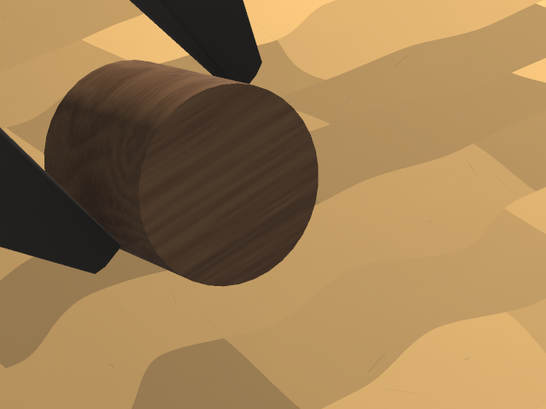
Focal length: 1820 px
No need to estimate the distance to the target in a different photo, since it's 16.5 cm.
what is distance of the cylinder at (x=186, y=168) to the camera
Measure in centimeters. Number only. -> 27.5
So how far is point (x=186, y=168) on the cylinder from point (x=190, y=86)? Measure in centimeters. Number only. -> 1.3
